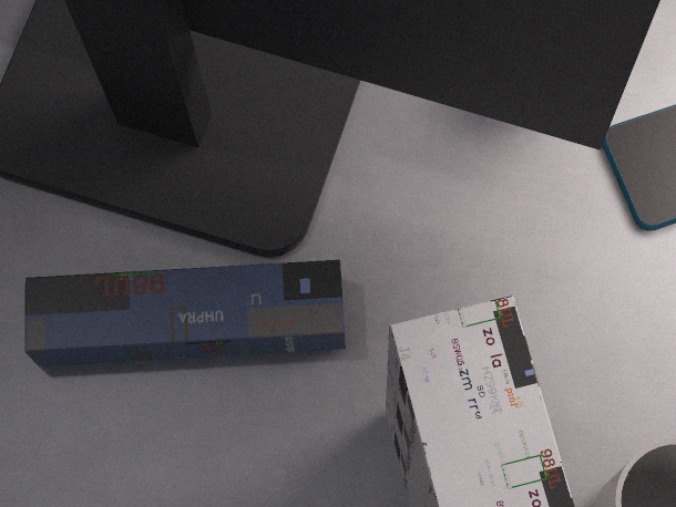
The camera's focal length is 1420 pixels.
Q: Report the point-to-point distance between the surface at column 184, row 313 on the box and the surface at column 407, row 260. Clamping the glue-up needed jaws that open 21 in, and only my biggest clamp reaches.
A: Just about 5.8 in.
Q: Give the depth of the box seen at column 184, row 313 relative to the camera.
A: Maybe 33.3 in.
